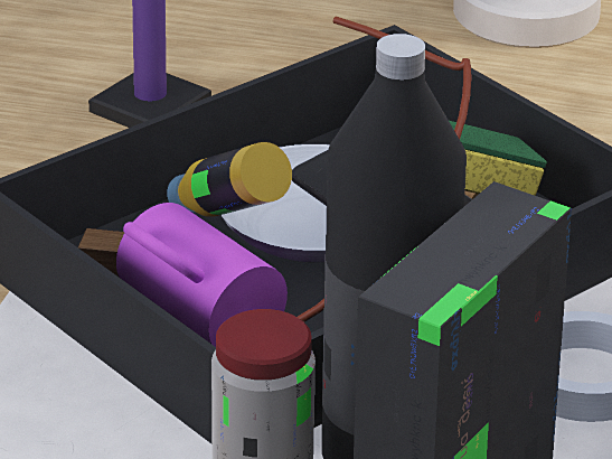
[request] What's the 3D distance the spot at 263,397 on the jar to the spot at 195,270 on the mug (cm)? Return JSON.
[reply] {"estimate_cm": 23}
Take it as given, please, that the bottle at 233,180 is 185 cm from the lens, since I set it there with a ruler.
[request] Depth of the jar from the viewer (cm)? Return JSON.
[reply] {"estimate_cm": 158}
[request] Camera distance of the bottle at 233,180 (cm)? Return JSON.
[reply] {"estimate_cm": 185}
